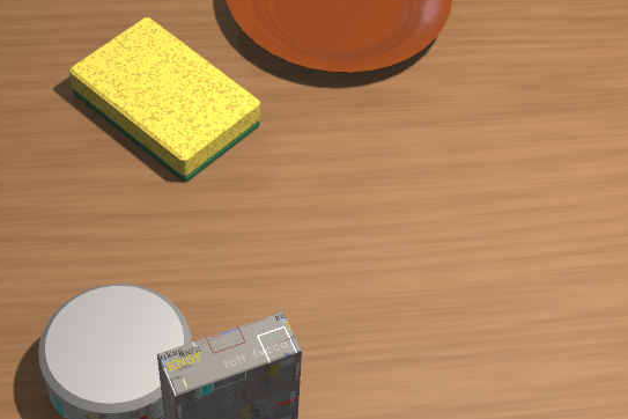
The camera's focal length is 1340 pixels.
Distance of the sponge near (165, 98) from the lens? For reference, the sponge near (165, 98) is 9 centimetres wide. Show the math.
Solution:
Actual size = 9.0 cm (as stated)
Edge pixels: (131, 139), (198, 55)
Size in pixels = sqrt((198 - 131)^2 + (139 - 55)^2) = 107 px
Depth = focal length * actual size / size in pixels = 1340 * 9.0 / 107 = 112.7 cm
